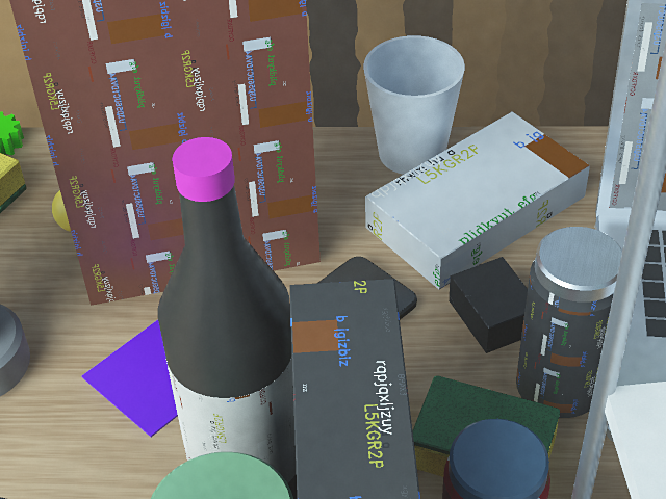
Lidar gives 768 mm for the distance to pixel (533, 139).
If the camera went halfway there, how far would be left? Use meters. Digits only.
0.384

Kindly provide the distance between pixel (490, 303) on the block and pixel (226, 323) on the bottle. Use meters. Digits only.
0.224

